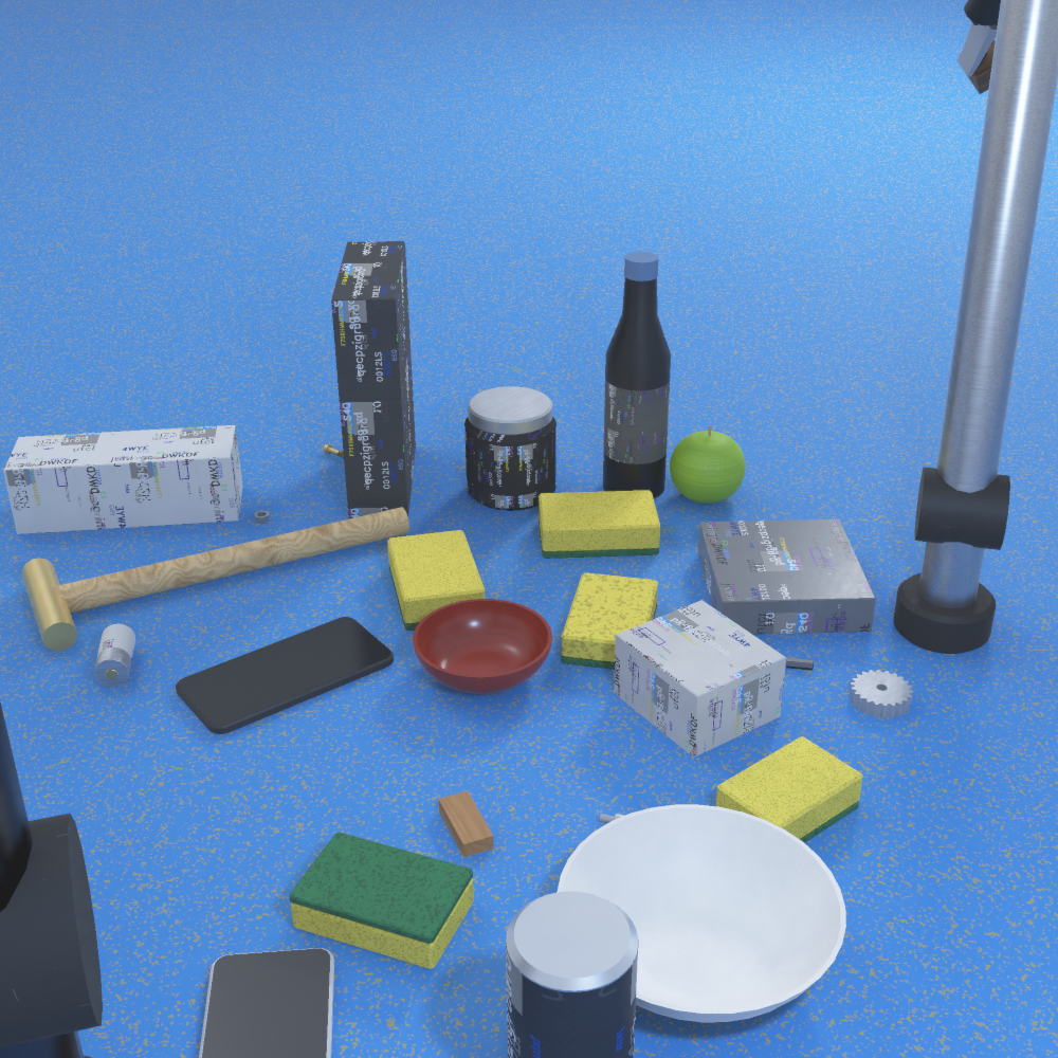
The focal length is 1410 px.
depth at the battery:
108.3cm
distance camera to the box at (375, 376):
123.9cm
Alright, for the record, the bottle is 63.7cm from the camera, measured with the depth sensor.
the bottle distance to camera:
63.7cm
